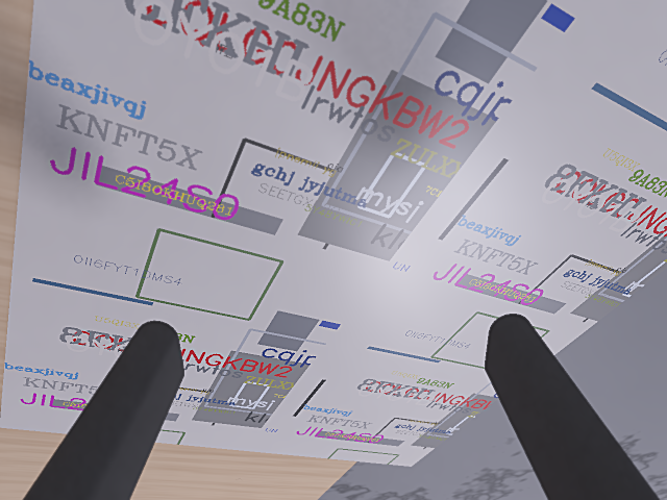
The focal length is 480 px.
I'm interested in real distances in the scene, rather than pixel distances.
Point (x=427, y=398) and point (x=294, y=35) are 17.7 centimeters apart.
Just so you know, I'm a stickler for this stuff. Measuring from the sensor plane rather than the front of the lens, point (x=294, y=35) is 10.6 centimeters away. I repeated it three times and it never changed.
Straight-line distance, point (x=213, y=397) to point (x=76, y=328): 6.6 centimeters.
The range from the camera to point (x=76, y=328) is 16.5 centimeters.
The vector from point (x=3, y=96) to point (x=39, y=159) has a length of 1.7 centimeters.
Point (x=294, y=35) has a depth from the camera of 10.6 centimeters.
